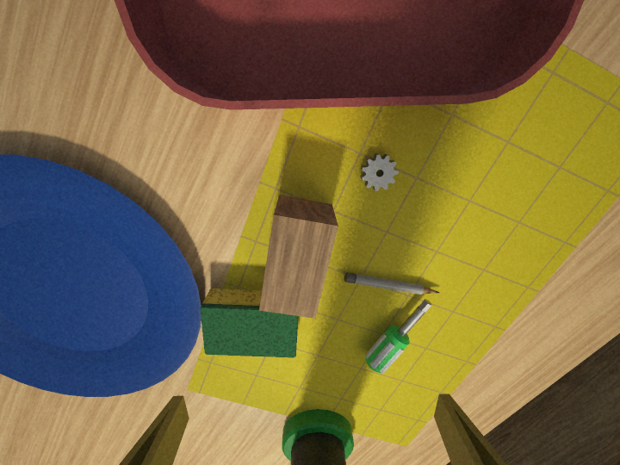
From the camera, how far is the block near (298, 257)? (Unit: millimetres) 218
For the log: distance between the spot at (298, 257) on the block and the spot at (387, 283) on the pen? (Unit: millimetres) 108
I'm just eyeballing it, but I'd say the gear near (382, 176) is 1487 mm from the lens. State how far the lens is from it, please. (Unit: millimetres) 239
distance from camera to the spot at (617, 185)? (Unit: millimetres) 254
